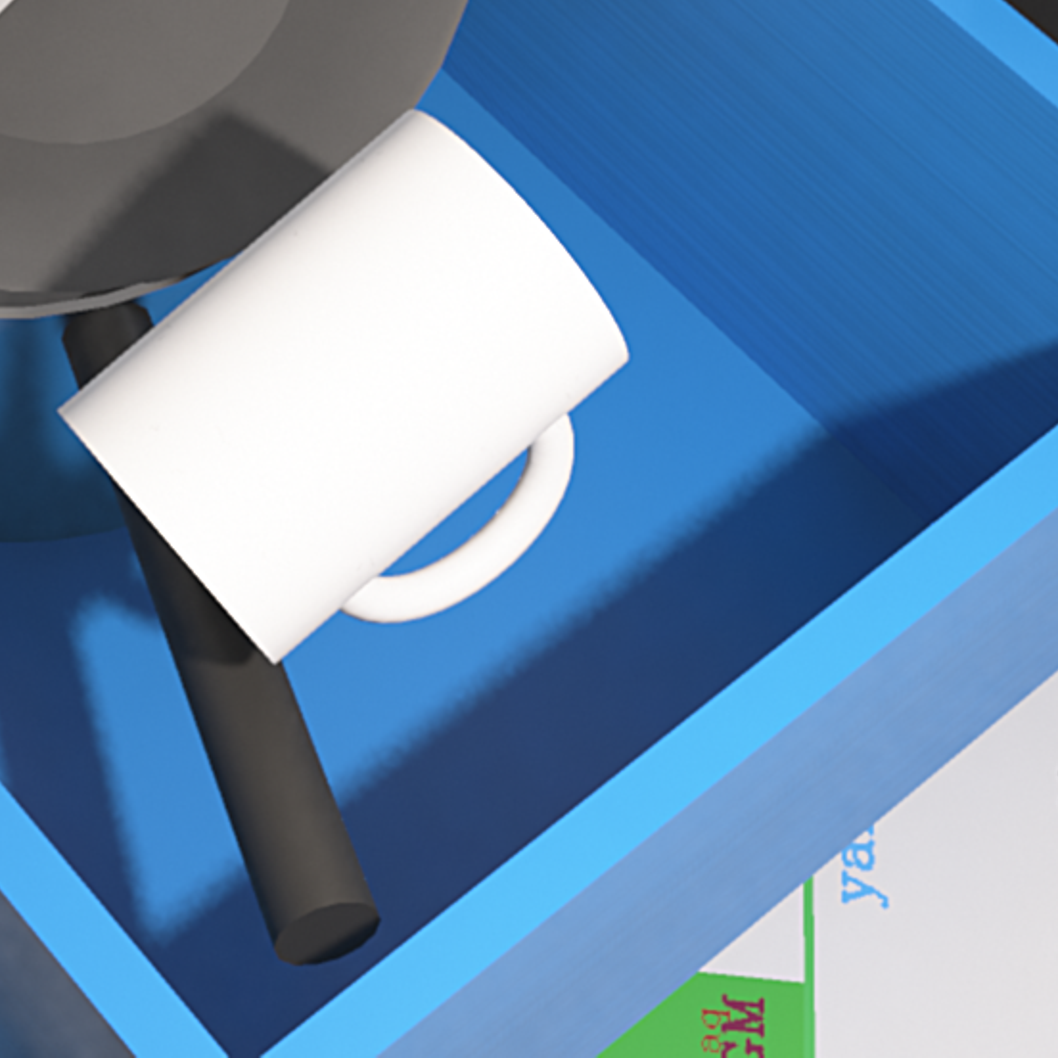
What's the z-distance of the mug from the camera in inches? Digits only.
20.4
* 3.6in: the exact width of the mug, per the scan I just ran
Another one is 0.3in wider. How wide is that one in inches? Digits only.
3.9
